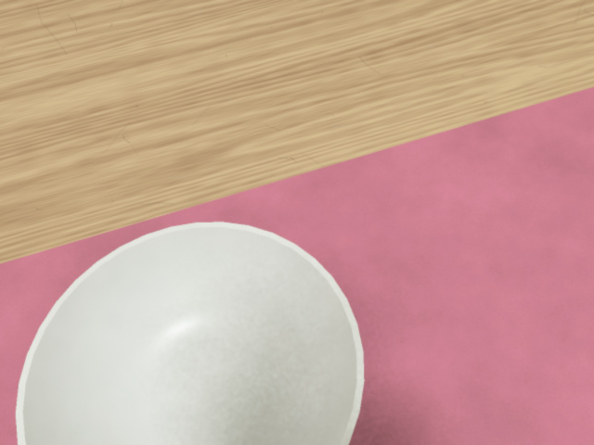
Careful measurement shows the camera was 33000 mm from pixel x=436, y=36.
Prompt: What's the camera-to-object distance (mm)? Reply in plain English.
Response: It looks closer to 436 mm, so I'd double-check that 33000 mm.

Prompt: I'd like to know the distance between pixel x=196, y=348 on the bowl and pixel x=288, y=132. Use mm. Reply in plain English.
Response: It's about 157 mm.

